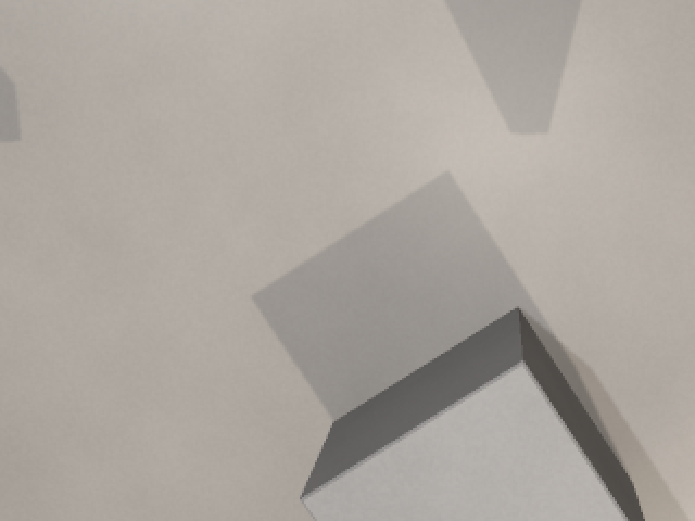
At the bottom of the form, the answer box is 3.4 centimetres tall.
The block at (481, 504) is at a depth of 19.3 centimetres.
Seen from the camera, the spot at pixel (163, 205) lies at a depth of 23.6 centimetres.
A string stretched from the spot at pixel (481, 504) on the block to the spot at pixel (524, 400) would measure 1.9 centimetres.
